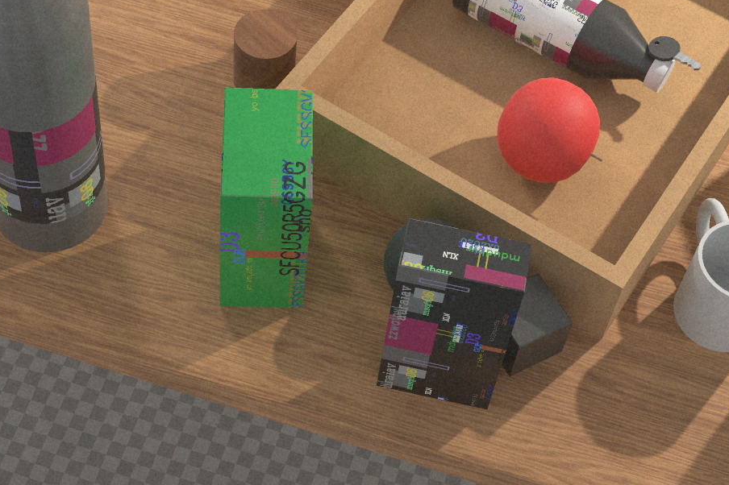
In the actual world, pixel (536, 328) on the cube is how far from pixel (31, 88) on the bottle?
393mm
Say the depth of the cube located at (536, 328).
1149mm
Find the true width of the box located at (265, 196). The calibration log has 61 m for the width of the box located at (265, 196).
It looks closer to 61mm, so I'd double-check that 61 m.
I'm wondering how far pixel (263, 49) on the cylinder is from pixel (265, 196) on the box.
220mm
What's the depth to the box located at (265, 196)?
1073mm
